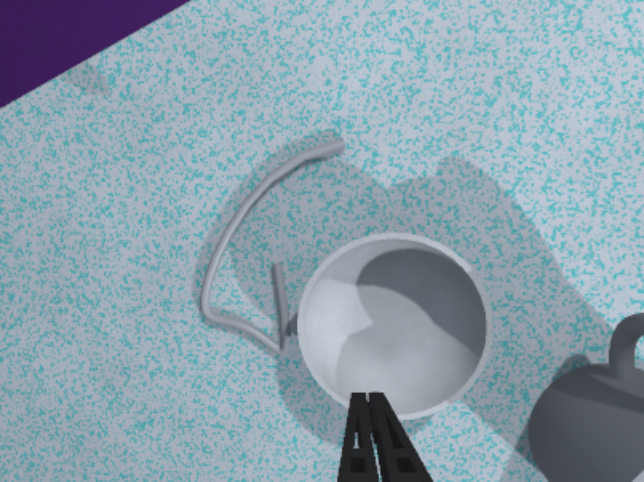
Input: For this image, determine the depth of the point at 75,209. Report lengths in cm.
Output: about 24.6 cm
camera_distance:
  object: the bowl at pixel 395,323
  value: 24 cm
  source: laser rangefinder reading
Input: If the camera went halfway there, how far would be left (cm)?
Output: 12 cm
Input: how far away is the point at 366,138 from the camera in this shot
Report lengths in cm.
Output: about 23.9 cm
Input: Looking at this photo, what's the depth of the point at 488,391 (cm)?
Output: about 24.2 cm
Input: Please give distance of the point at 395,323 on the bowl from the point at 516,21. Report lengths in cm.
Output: about 17.4 cm
